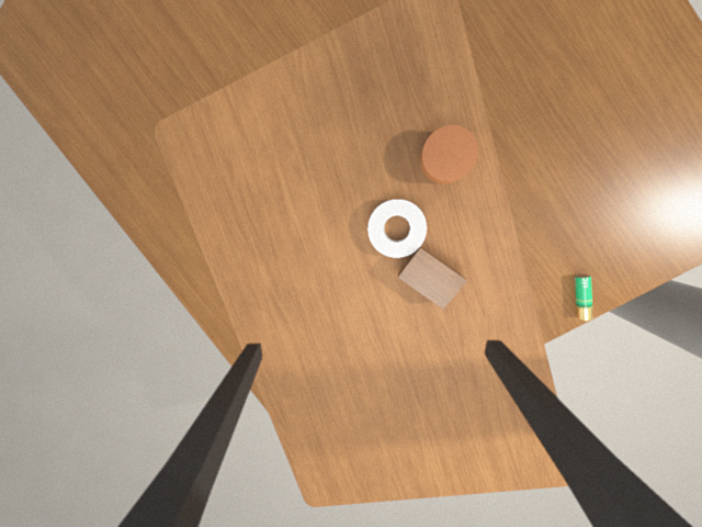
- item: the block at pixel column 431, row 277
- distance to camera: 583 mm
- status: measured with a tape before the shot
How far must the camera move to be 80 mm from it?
503 mm.
